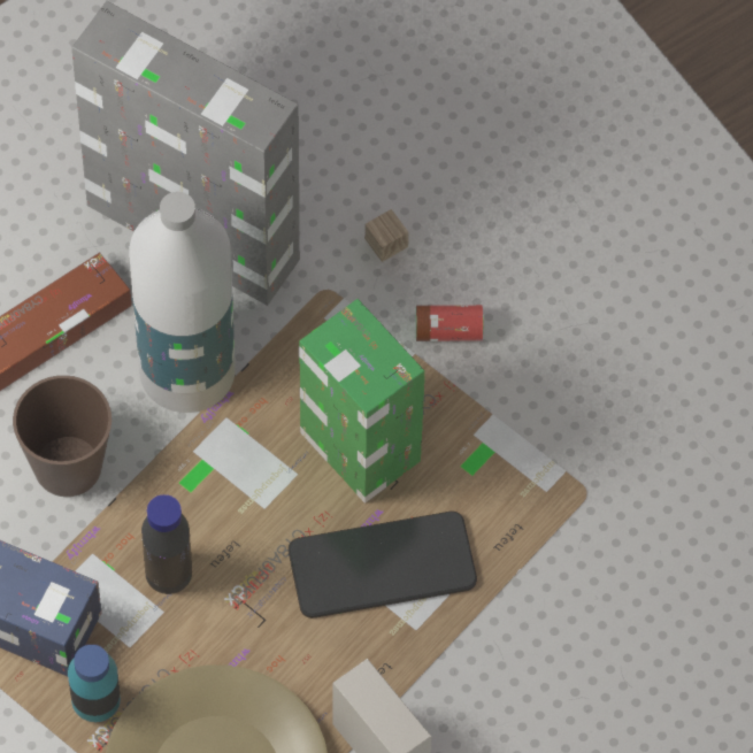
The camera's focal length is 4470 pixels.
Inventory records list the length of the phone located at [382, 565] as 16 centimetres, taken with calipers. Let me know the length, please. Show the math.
Real span ≈ 16.0 cm (as stated)
No estimate is needed, so the answer is 16.0 cm.
